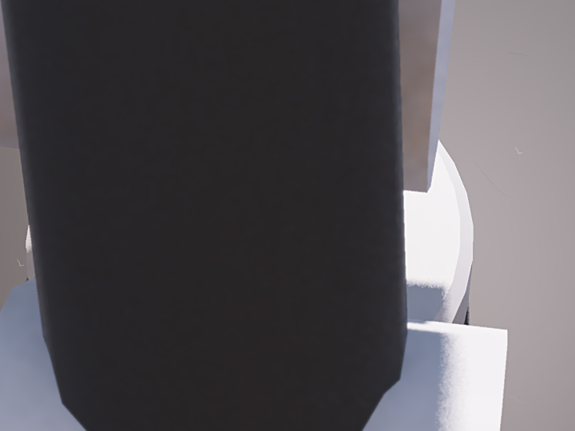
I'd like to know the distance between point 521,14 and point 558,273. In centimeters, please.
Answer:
Around 10.2 centimetres
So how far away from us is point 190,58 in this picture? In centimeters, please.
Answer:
Around 34 centimetres
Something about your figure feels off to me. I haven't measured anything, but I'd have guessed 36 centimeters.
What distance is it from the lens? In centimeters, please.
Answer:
Around 34 centimetres
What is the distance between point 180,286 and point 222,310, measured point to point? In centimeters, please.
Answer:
Around 1 centimetre
